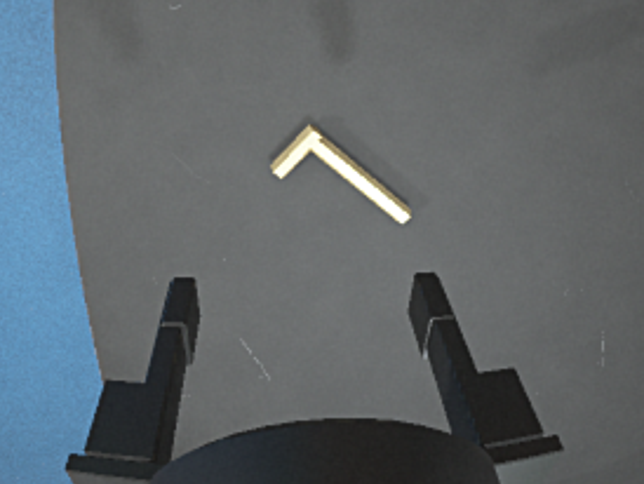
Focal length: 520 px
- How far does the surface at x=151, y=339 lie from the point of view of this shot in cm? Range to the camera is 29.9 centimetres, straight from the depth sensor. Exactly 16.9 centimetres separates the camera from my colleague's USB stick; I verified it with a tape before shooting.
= 29.9
